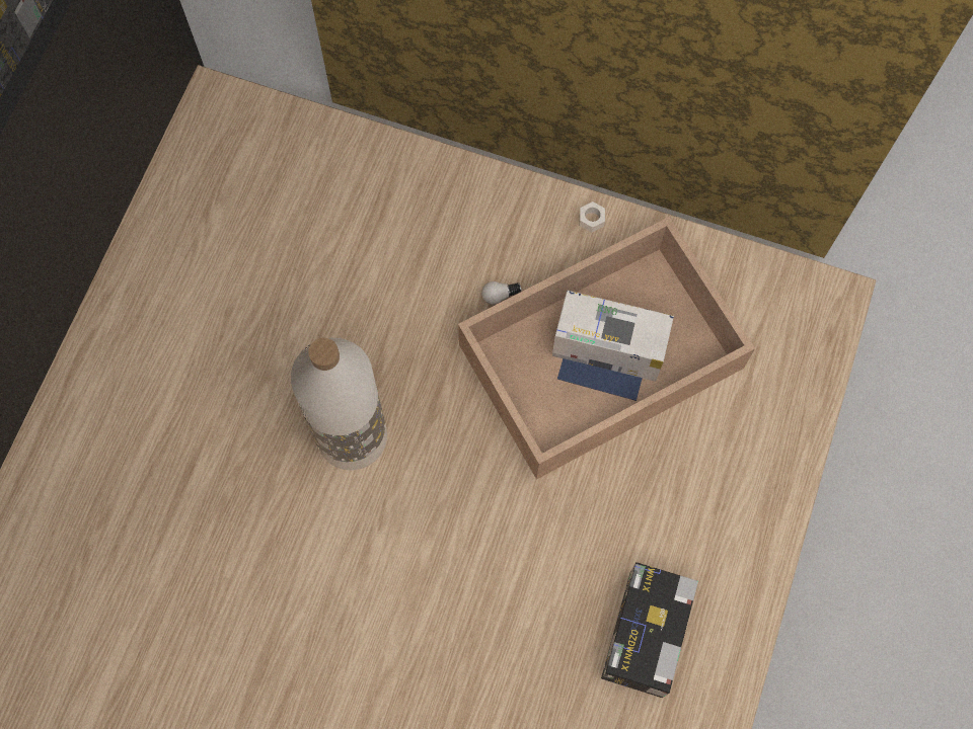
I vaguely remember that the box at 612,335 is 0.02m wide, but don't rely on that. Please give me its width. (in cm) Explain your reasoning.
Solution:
Depth ≈ 161.7 cm
Endpoints: (604, 367), (620, 302)
Span in pixels = √((620 - 604)² + (367 - 302)²) = 67 px
Focal length ≈ 1320 px
Actual span = depth · span in pixels / focal length = 161.7 · 67 / 1320 = 8.2 cm
